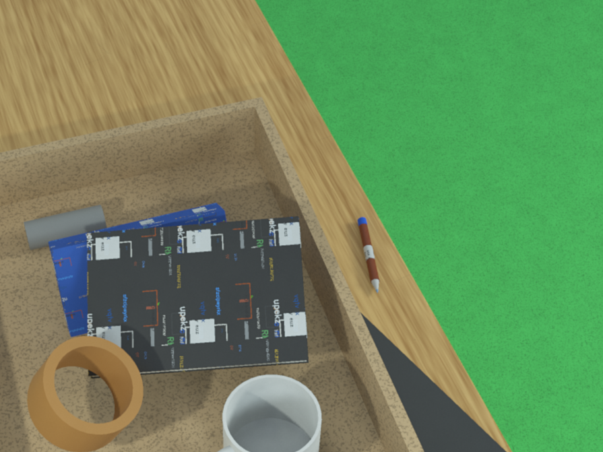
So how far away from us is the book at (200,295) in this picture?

about 46.6 inches

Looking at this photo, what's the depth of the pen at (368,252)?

about 52.6 inches

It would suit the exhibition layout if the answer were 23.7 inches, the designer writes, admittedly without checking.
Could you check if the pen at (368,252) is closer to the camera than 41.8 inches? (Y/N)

N

